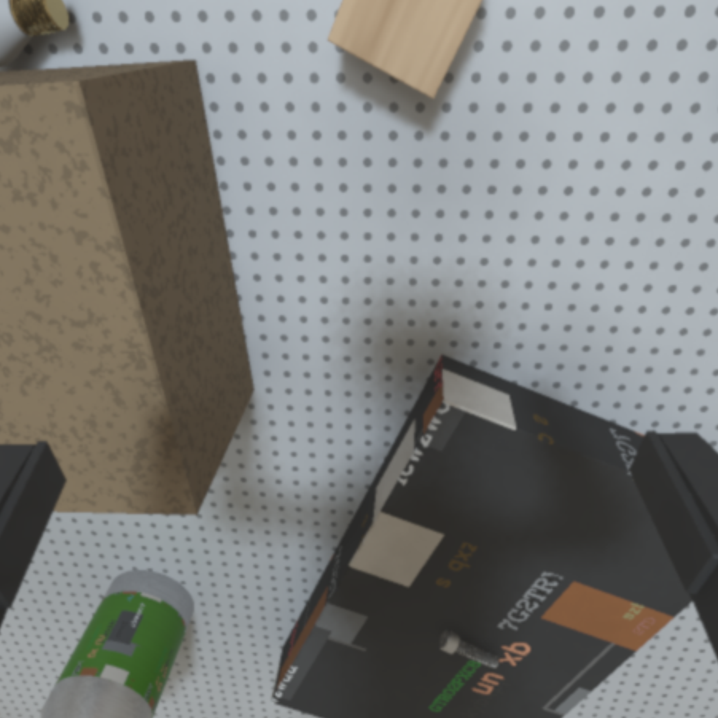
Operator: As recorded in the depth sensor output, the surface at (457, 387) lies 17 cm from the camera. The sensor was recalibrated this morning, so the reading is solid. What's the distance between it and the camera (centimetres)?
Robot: 17
